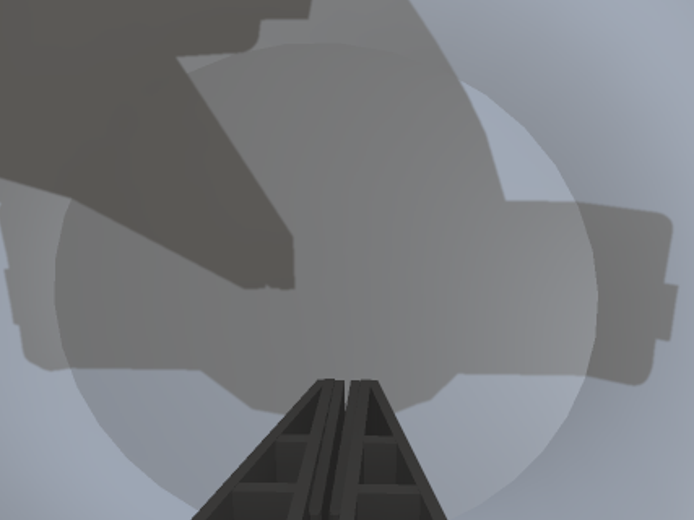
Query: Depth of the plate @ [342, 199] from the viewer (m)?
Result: About 0.143 meters
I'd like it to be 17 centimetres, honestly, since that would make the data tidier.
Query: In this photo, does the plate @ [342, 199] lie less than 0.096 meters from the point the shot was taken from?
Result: No
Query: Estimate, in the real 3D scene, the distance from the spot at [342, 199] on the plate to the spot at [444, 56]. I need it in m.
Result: About 0.036 meters
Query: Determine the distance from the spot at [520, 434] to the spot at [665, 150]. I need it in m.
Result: About 0.072 meters
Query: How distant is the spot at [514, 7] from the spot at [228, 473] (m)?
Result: About 0.122 meters
